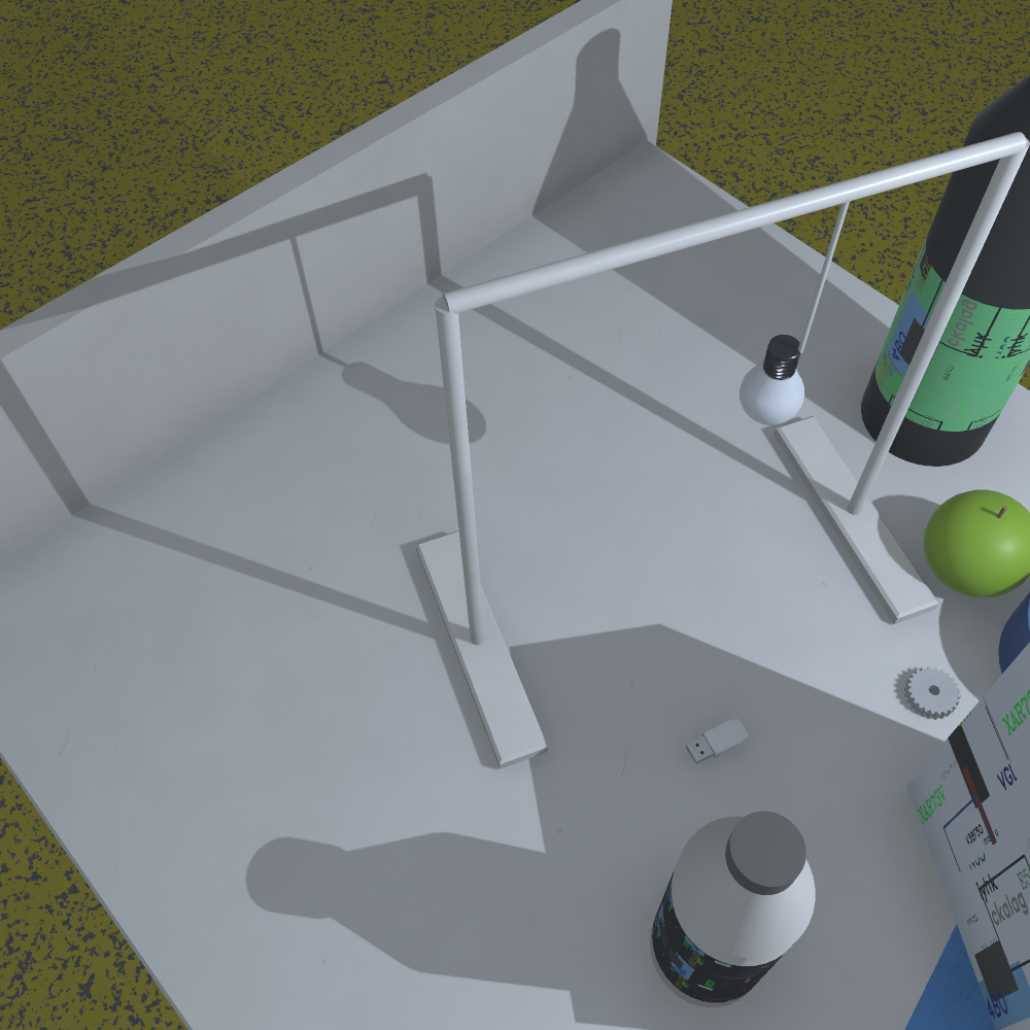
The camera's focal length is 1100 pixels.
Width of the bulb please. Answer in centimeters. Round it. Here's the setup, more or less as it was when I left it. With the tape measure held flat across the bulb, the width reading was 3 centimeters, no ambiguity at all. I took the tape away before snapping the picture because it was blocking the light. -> 3 centimeters
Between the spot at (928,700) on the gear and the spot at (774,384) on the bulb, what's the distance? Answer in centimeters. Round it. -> 23 centimeters
